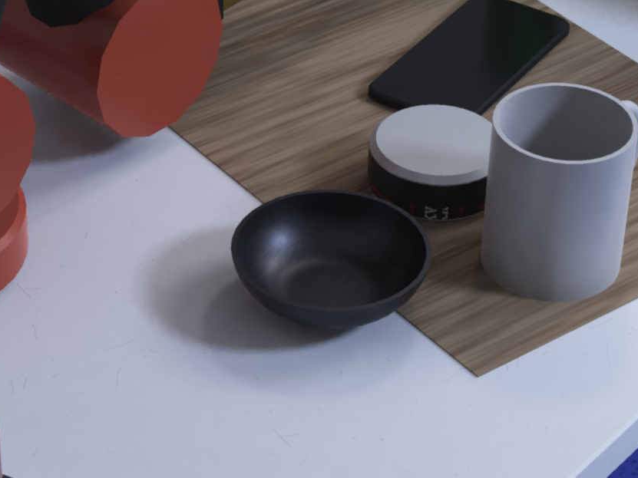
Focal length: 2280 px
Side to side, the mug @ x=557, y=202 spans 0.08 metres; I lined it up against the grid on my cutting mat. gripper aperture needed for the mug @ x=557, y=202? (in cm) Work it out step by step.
True size ≈ 8.0 cm (as stated)
Answer: 8.0 cm
